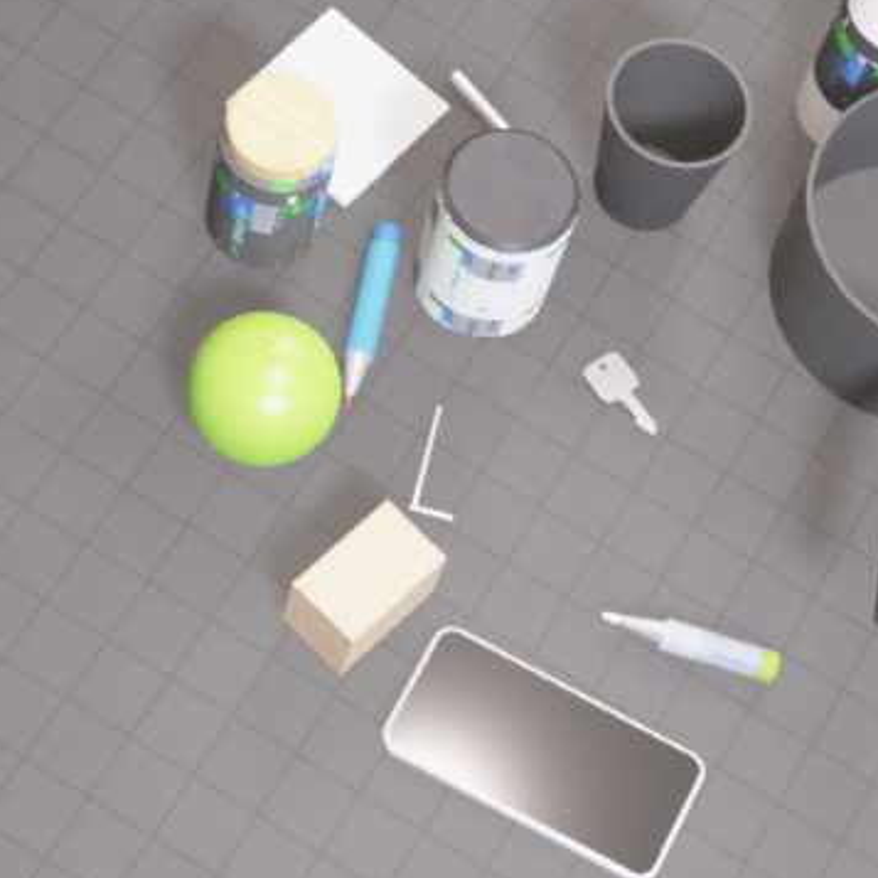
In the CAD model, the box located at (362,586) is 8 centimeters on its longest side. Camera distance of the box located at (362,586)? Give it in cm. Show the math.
True span = 8.0 cm (as stated)
Edges: (306, 639), (420, 534)
Apparent span = √((420 − 306)² + (639 − 534)²) = 155 px
Focal length ≈ 3110 px
Distance from the camera = focal length × true span ÷ apparent span = 3110 × 8.0 ÷ 155 = 160.5 cm
